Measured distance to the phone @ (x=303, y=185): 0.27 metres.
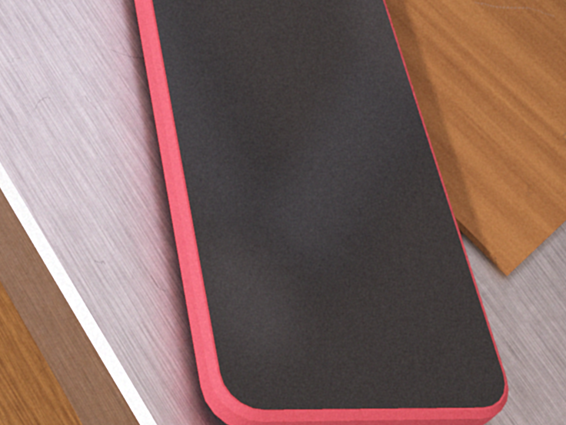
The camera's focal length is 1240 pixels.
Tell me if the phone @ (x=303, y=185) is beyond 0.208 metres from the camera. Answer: yes
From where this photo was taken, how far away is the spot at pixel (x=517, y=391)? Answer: The camera sees the spot at pixel (x=517, y=391) at a depth of 0.272 metres.
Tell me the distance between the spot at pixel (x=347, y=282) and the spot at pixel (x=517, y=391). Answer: Taking depth into account, the spot at pixel (x=347, y=282) and the spot at pixel (x=517, y=391) are 0.047 metres apart.
